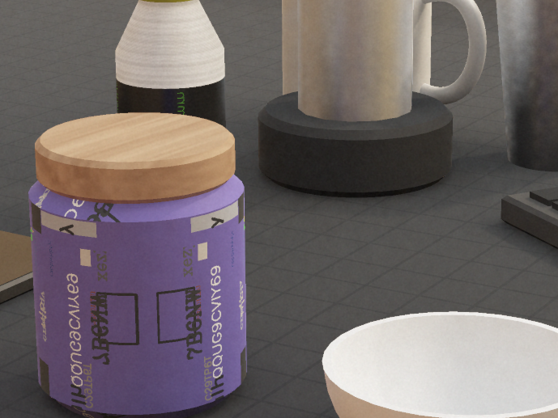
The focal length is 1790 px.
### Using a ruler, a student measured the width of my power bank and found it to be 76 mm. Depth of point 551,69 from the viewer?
918 mm

